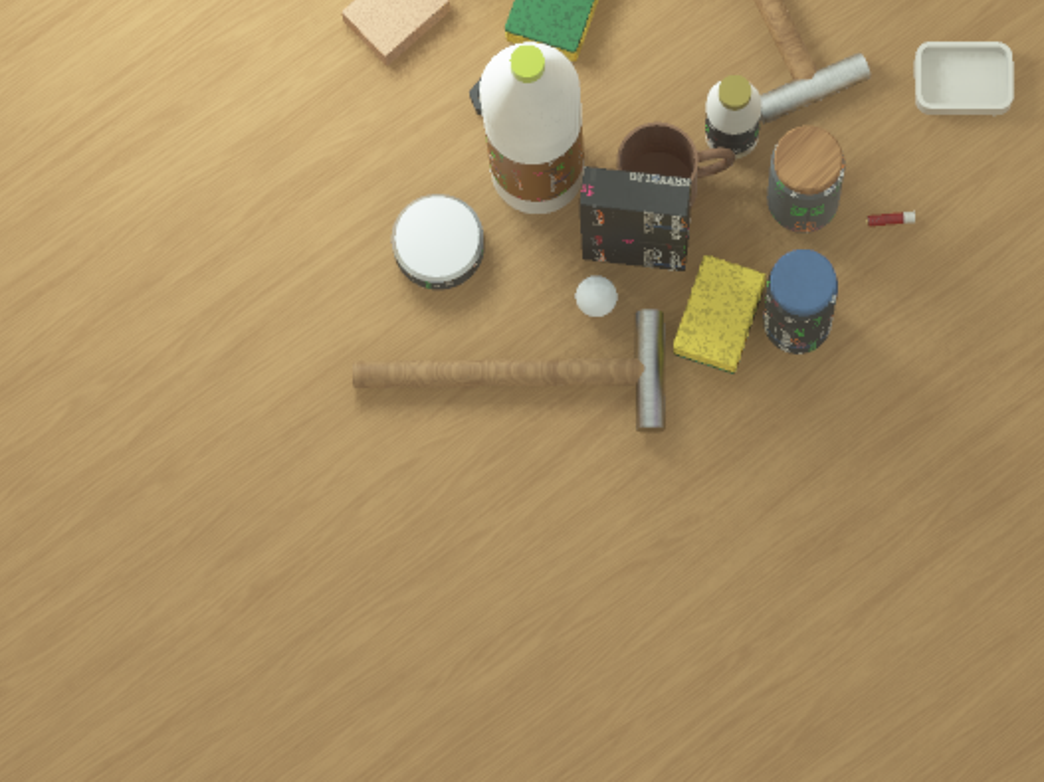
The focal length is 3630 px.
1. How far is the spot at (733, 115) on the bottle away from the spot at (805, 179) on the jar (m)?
roughly 0.1 metres
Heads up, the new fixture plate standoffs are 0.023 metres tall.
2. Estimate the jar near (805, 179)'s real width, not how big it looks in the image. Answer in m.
roughly 0.07 metres
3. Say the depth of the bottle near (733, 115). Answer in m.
roughly 3.31 metres
